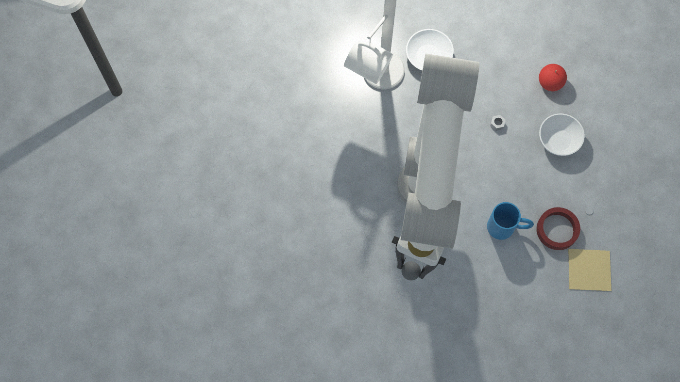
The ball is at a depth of 2.07 metres.
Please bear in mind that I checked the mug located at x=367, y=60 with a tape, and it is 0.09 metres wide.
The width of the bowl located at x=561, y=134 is 0.11 metres.
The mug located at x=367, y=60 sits 2.25 metres from the camera.
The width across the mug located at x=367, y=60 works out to 0.09 metres.
